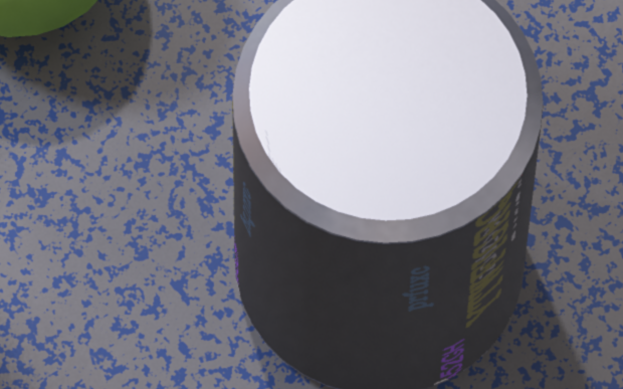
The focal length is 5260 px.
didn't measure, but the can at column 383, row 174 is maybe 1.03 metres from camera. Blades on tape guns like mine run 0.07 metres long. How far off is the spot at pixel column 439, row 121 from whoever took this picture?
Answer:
roughly 1.25 metres
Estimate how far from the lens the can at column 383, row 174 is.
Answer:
roughly 1.24 metres
